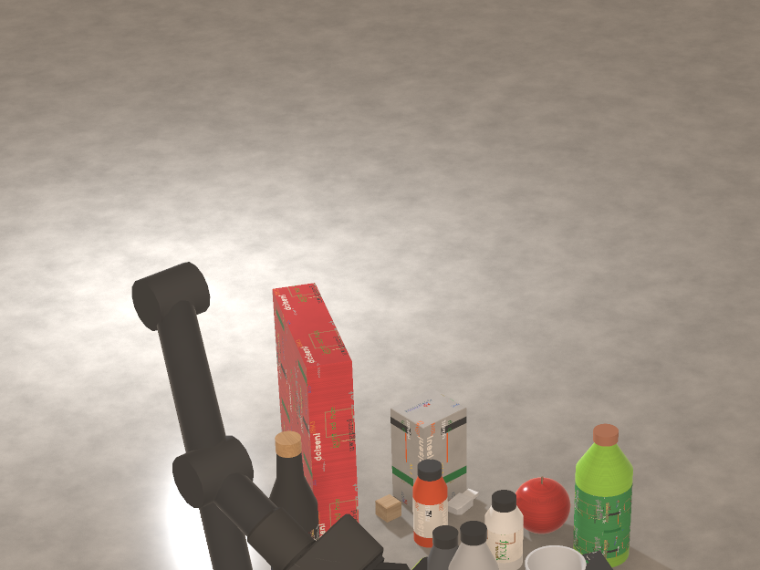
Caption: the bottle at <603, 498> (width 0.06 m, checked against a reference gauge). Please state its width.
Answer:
0.06 m.
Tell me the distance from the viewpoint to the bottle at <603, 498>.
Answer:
Roughly 2.12 m.
